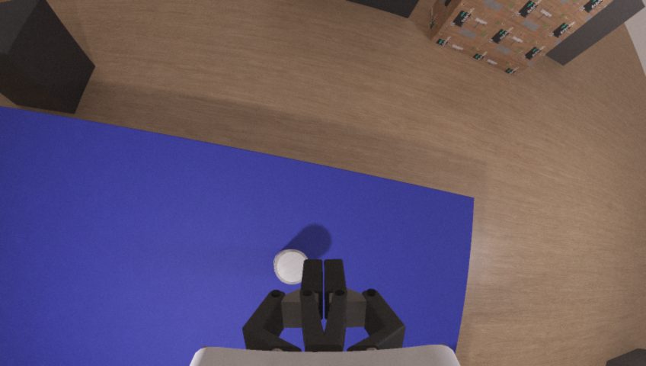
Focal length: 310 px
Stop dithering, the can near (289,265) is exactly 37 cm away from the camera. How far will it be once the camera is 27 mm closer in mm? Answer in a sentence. That comes to 343 mm.
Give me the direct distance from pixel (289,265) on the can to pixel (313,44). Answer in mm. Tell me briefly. 1155 mm
